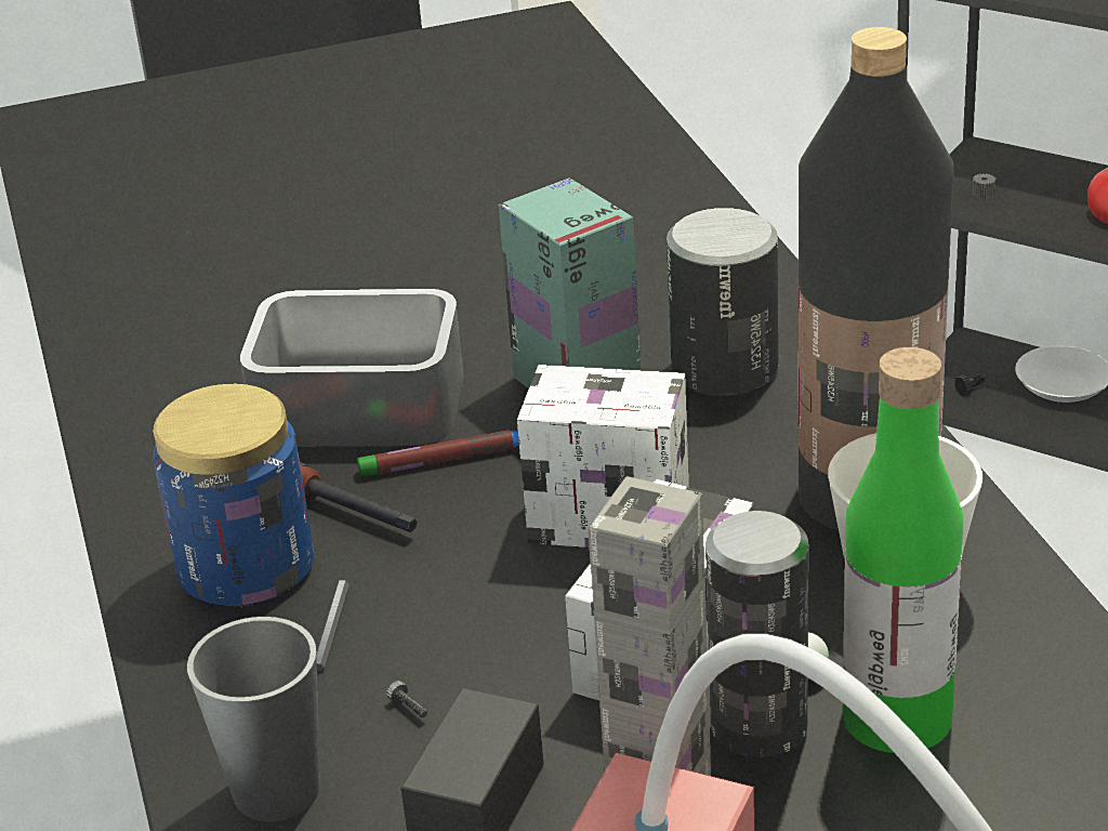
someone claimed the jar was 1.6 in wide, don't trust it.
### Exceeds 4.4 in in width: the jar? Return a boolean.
False

